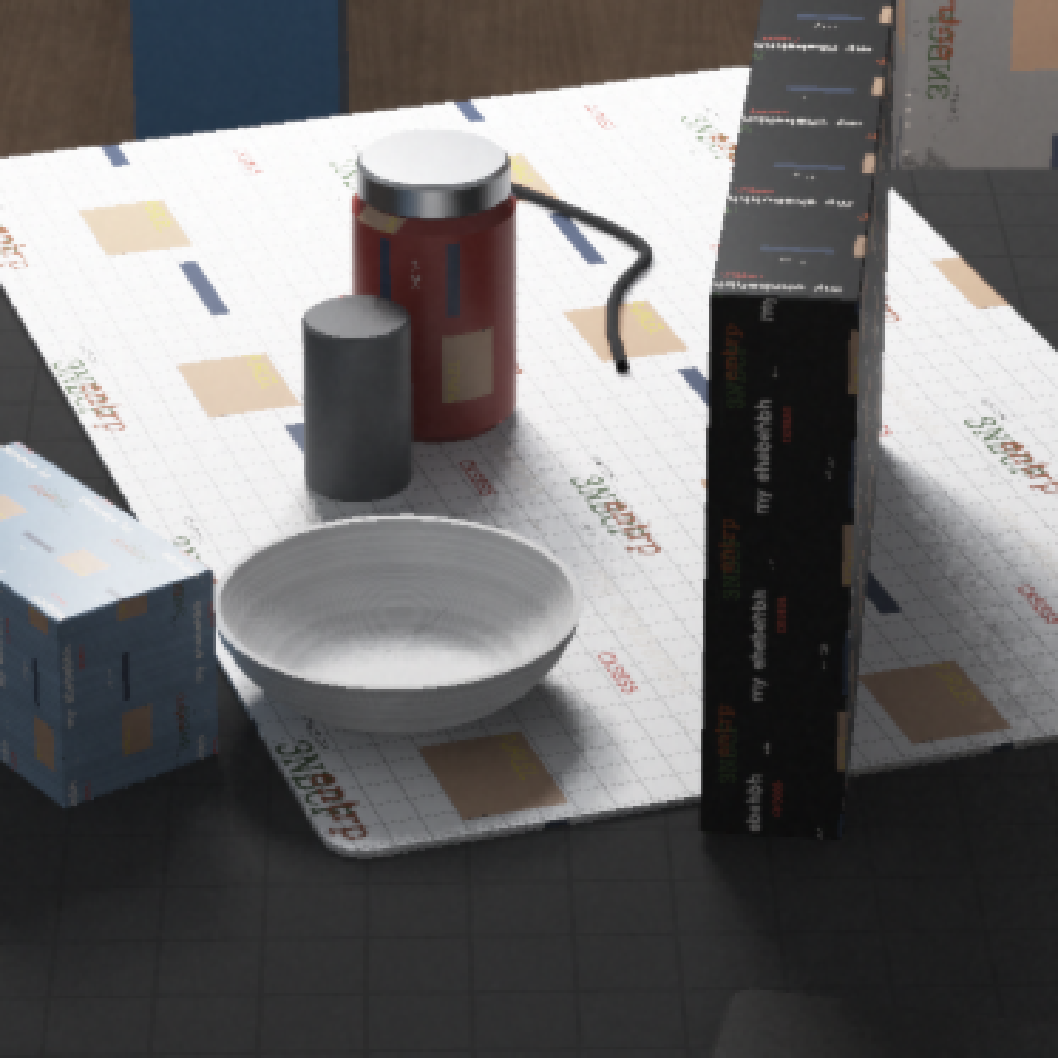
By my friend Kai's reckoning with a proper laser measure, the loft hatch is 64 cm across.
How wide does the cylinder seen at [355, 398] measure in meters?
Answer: 0.04
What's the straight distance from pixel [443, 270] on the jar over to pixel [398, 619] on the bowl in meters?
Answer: 0.17
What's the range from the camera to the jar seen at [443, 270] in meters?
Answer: 1.95
